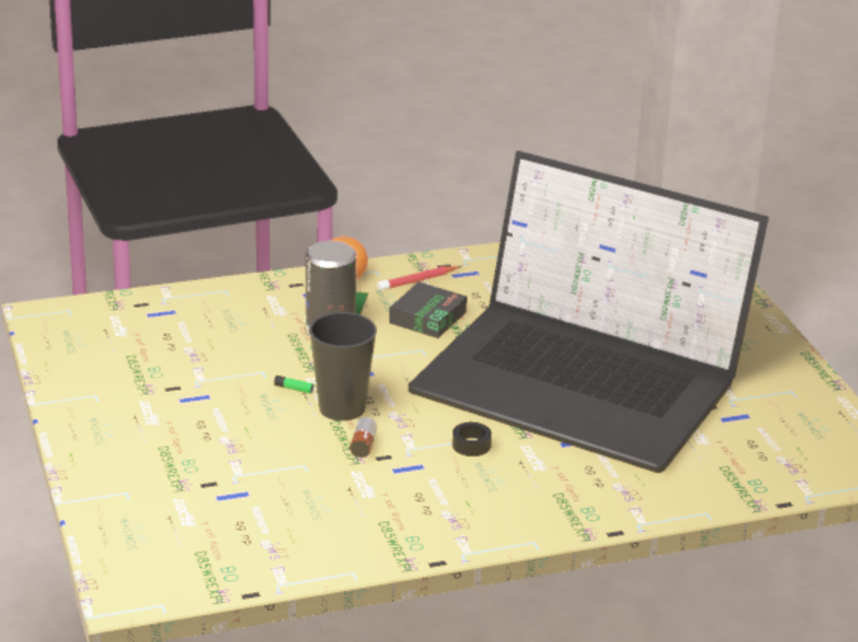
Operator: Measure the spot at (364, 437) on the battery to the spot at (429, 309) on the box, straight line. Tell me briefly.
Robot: Looks like 31 cm.
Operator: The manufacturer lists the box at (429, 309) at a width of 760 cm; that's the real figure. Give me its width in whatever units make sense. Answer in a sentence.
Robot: Roughly 8 cm. The 760 cm figure must have the wrong number or unit.
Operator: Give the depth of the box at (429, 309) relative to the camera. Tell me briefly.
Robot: 273 cm, roughly.
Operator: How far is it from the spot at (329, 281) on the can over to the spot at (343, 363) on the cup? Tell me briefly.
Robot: Roughly 19 cm.
